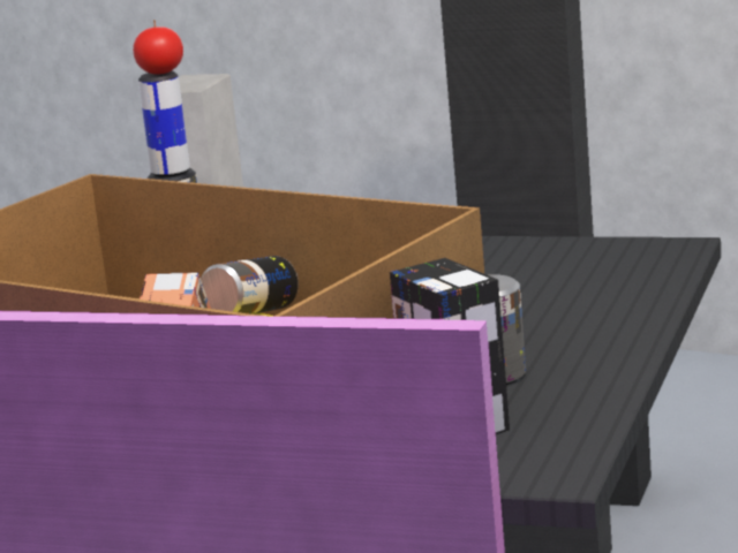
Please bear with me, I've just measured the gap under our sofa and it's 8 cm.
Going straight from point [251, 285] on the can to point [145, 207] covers 29 cm.
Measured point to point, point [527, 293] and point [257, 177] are 272 cm apart.
